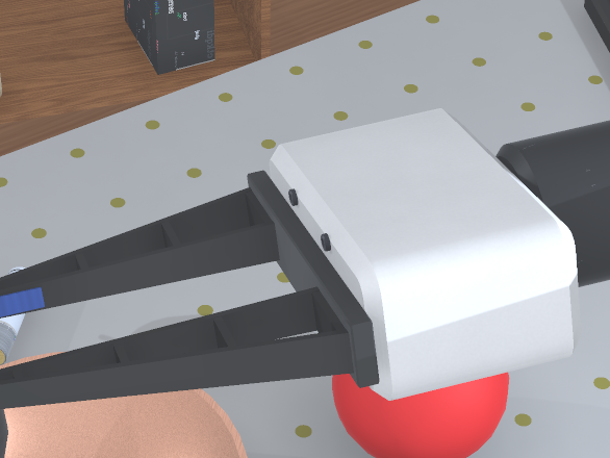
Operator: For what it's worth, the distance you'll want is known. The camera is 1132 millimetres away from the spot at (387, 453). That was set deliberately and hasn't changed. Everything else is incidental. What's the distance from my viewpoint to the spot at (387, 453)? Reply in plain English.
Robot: The spot at (387, 453) is at a depth of 1132 millimetres.
